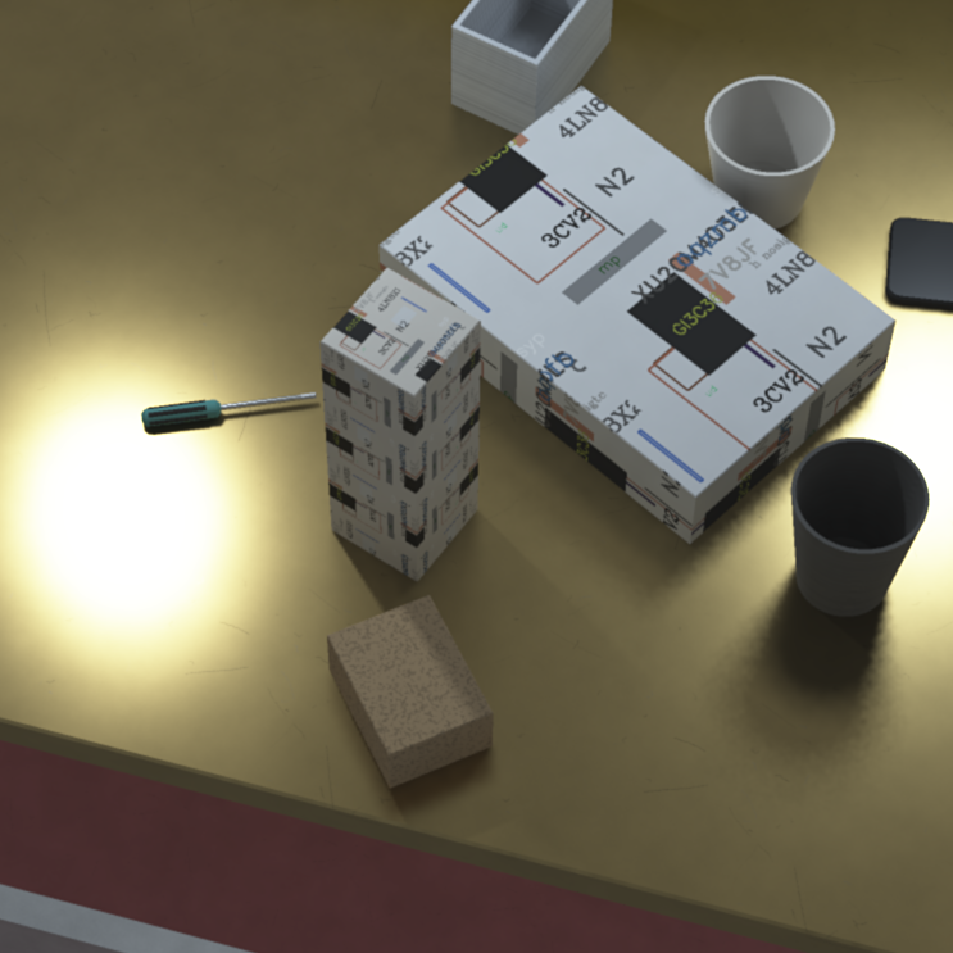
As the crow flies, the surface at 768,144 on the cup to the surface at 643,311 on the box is 0.2 metres.
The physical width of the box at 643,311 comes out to 0.2 metres.
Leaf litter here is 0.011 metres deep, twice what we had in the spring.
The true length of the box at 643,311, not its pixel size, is 0.3 metres.
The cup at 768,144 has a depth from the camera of 2.1 metres.
